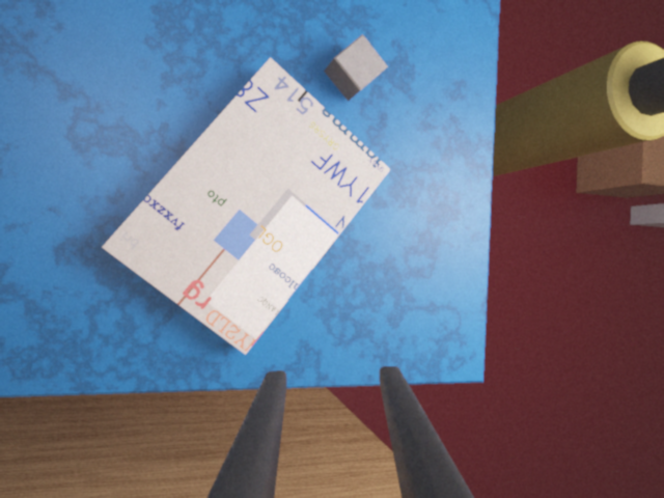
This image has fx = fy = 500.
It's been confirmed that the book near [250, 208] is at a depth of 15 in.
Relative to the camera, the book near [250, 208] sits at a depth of 15 in.
